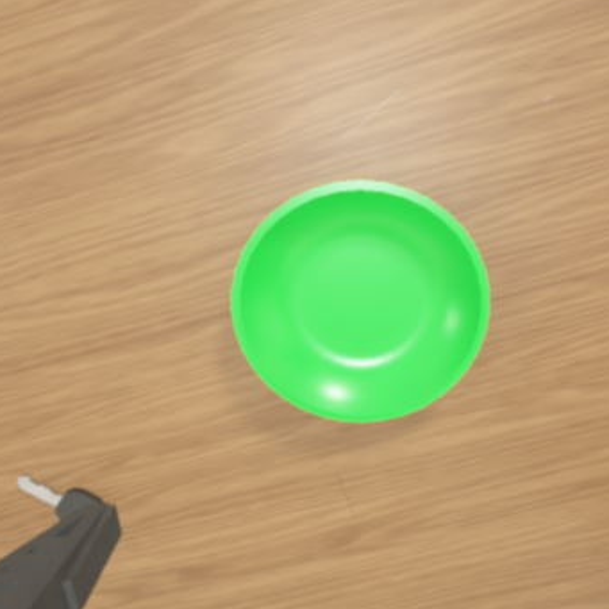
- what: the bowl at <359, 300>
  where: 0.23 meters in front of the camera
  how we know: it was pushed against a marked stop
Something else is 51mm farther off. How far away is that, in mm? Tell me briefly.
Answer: That comes to 281mm.
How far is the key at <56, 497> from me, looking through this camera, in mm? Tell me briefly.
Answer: The scene depth at the key at <56, 497> is 279mm.
